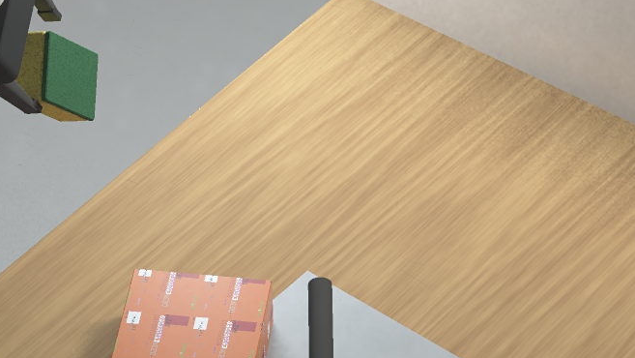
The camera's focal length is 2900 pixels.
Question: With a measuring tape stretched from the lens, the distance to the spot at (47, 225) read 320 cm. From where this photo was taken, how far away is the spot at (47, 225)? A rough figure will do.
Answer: 320 cm

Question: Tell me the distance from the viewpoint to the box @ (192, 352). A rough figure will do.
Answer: 207 cm

